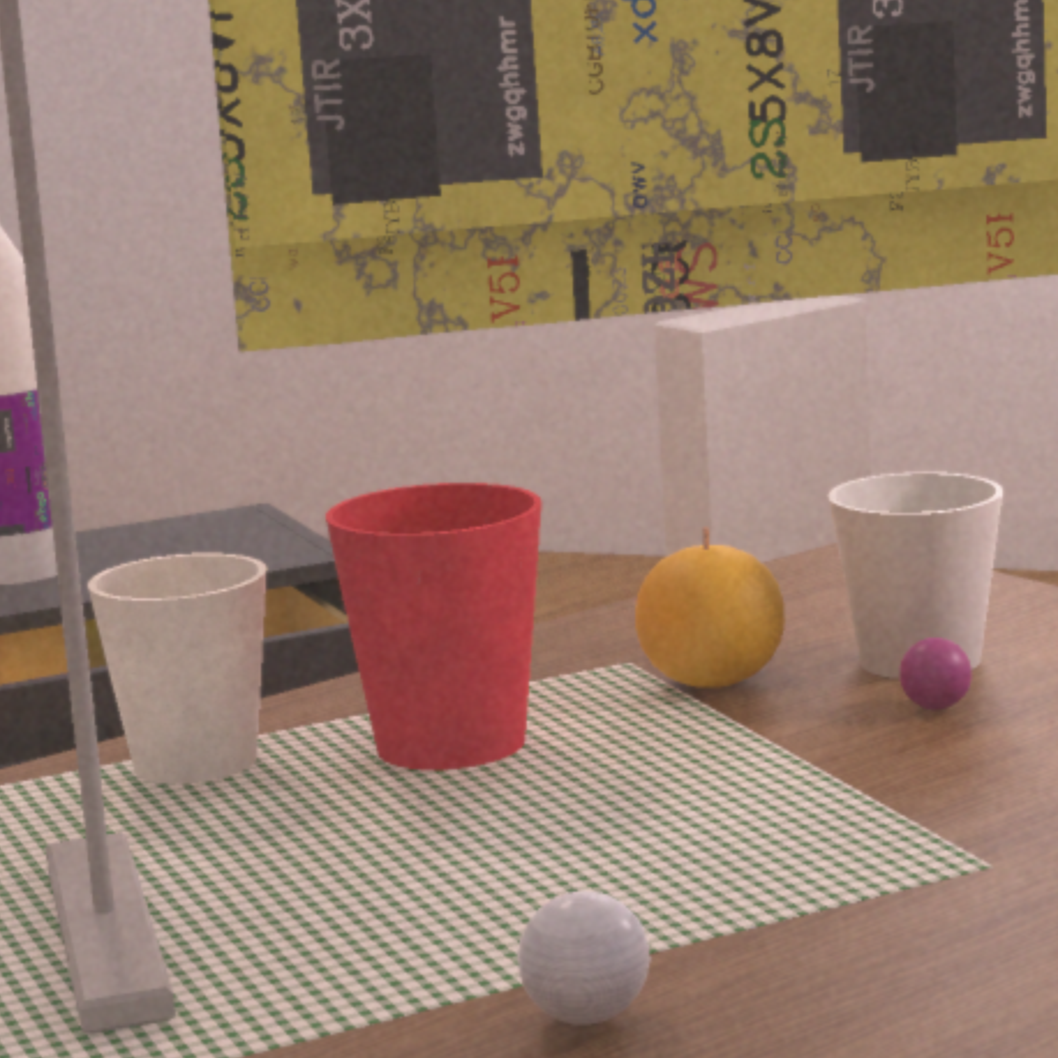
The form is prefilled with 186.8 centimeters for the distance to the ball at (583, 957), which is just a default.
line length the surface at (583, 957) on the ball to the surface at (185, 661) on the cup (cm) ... 31.7
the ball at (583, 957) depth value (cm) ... 87.4
